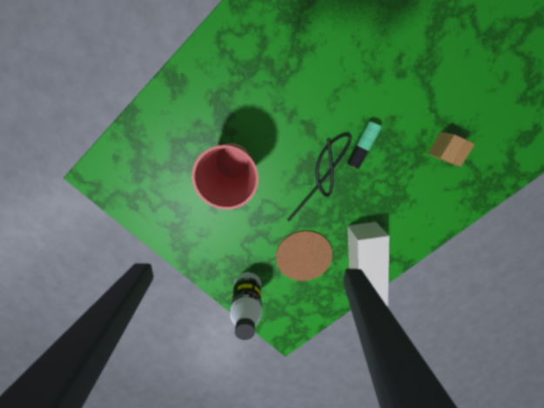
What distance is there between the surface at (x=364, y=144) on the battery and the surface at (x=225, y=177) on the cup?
21.7 cm
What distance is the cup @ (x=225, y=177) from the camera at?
44.4 cm
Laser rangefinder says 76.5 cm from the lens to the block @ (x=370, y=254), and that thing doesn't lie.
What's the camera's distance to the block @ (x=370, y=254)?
76.5 cm
